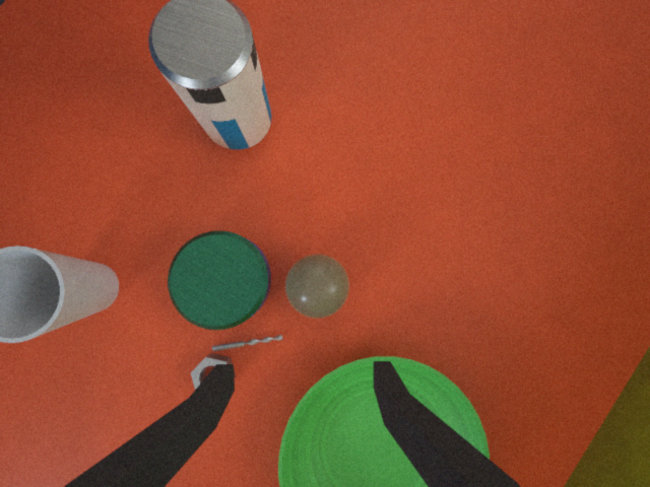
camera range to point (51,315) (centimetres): 29
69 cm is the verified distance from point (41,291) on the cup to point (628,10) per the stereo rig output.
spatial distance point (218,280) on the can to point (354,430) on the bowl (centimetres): 20
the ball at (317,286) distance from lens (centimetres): 31
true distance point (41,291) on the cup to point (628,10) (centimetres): 69
